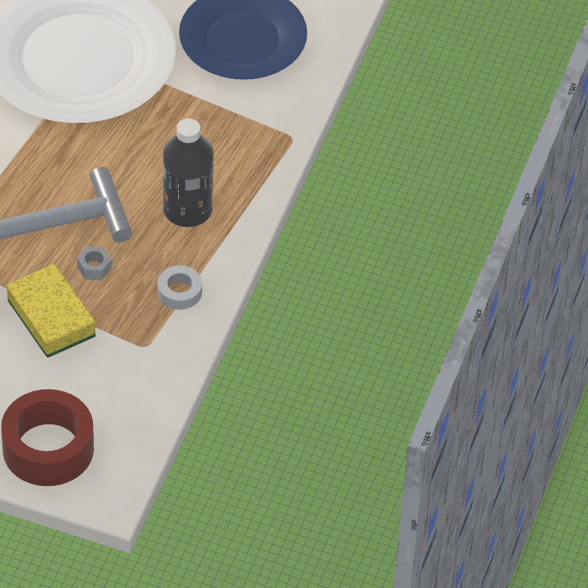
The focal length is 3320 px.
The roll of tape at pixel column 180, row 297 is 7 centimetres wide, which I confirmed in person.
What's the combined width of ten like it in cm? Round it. 70
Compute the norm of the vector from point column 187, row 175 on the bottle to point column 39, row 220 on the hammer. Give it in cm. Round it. 26
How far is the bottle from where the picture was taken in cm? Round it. 536
